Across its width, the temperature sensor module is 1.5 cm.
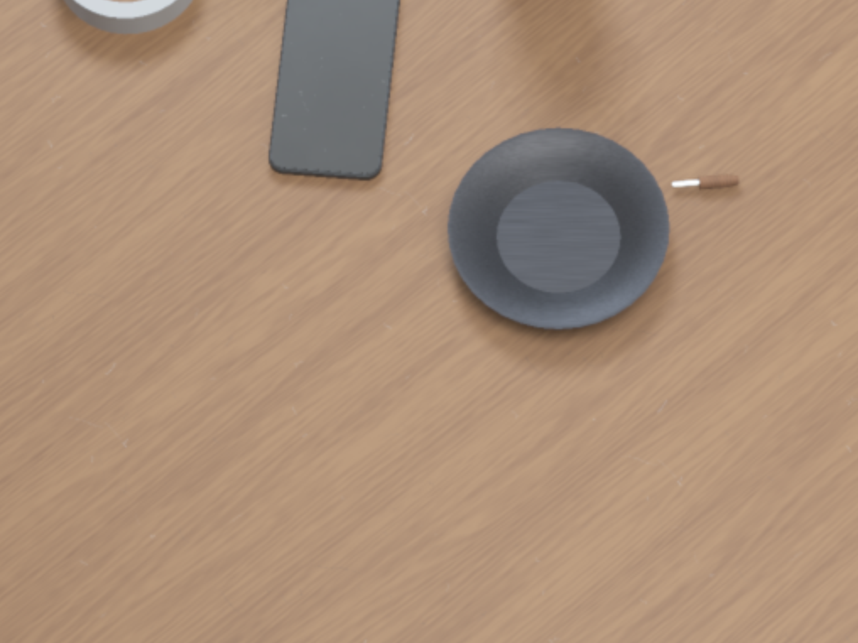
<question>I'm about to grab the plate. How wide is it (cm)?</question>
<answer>14 cm</answer>
